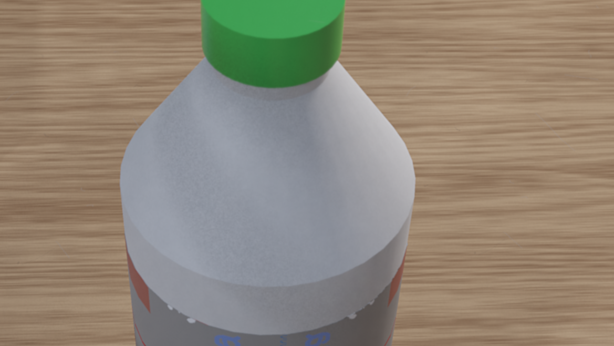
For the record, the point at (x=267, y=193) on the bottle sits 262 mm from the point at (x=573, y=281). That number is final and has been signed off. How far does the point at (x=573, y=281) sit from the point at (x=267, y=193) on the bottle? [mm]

262 mm

